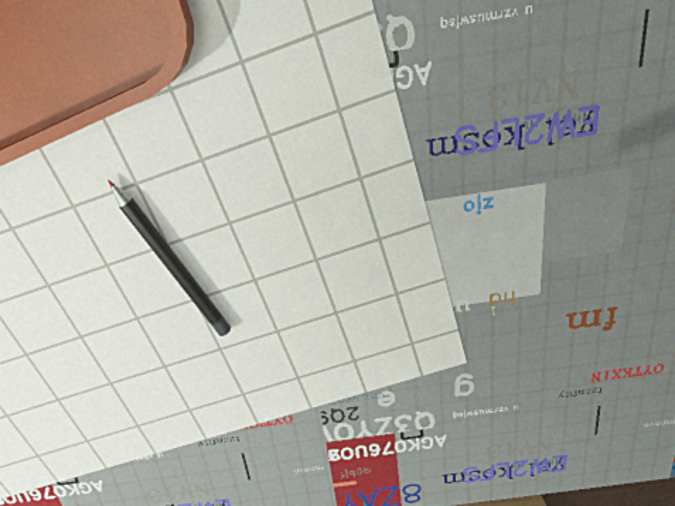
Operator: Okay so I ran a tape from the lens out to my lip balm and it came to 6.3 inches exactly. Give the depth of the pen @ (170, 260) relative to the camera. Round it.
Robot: 9 inches.
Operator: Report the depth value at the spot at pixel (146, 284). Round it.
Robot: 10 inches.
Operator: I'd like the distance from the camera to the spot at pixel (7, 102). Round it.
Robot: 8 inches.
